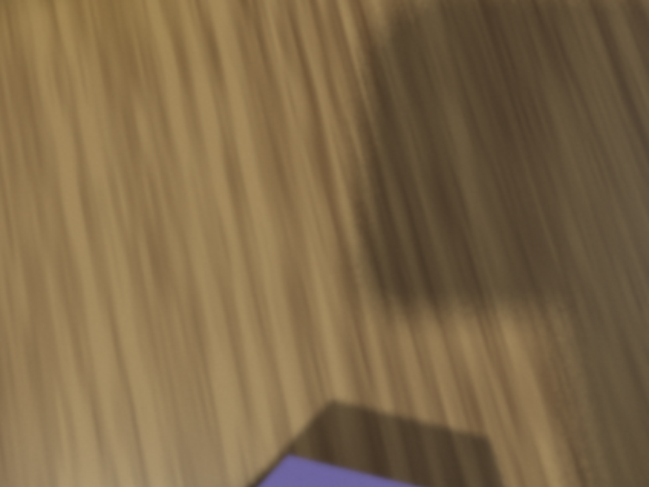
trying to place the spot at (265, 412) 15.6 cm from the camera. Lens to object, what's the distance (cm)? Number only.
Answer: 10.3
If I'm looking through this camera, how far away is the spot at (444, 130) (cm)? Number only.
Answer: 11.7
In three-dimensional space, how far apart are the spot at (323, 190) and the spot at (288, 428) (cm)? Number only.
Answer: 3.5
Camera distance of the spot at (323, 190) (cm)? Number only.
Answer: 11.3
